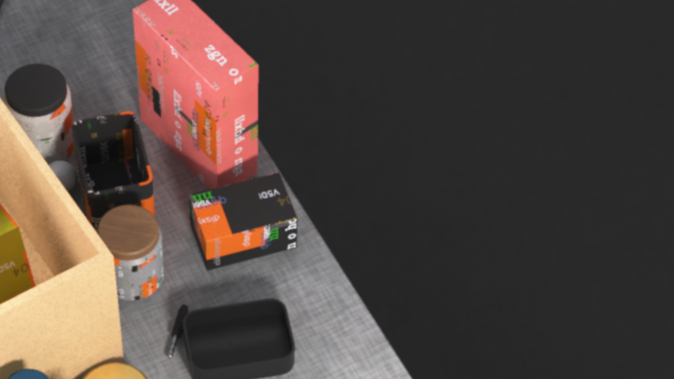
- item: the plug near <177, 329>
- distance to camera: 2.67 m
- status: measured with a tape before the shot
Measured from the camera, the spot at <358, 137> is 4.25 m away.
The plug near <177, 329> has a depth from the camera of 2.67 m.
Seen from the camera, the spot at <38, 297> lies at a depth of 2.41 m.
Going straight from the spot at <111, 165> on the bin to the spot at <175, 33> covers 0.27 m.
